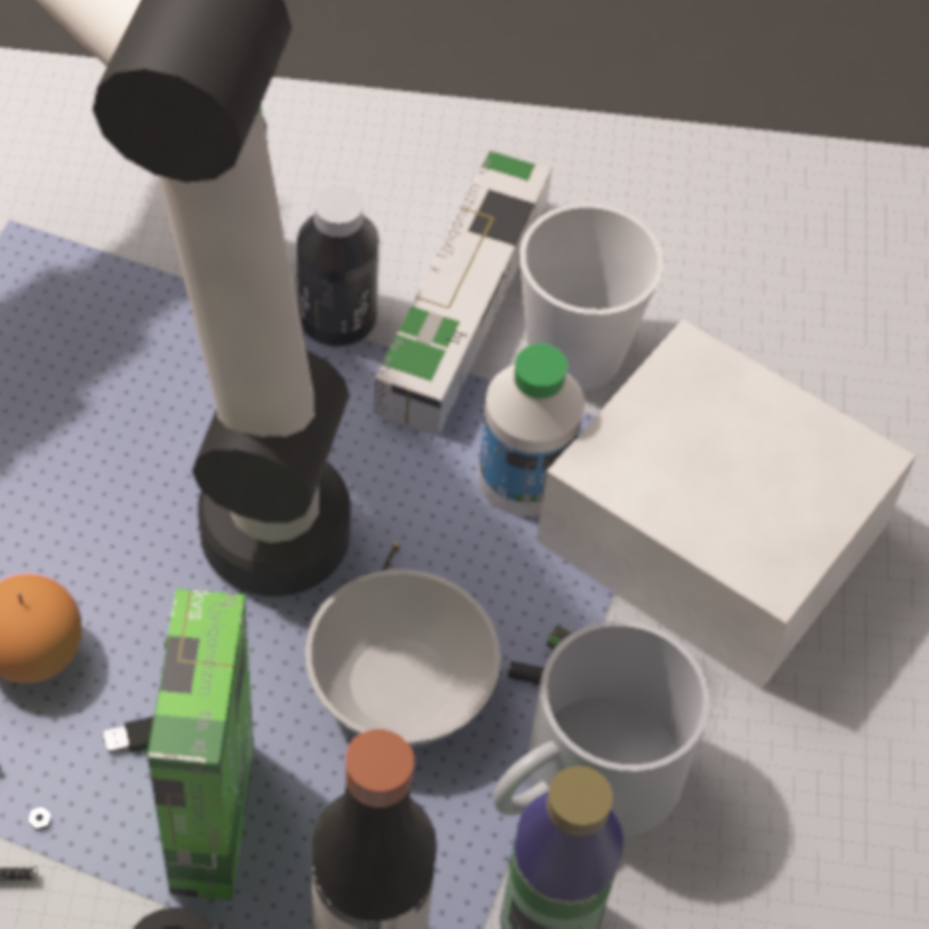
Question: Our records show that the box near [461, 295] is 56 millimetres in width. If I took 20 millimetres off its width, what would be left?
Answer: 36 millimetres.

